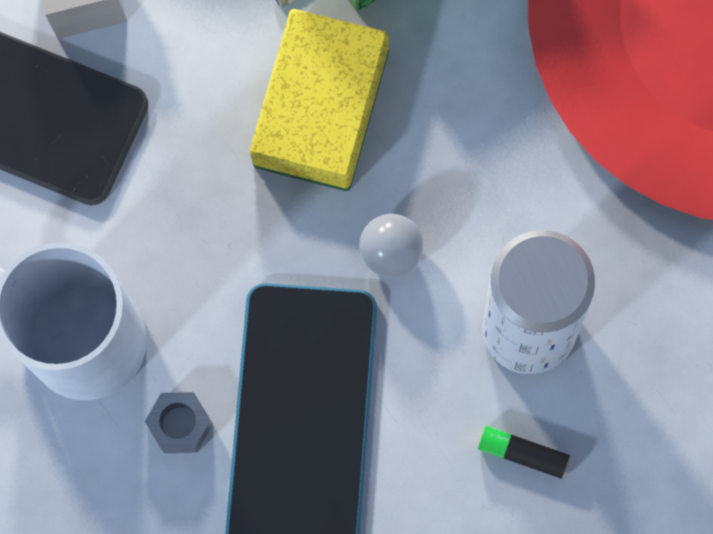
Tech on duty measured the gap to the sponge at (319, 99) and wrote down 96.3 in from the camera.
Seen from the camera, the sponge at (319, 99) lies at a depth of 96.3 in.
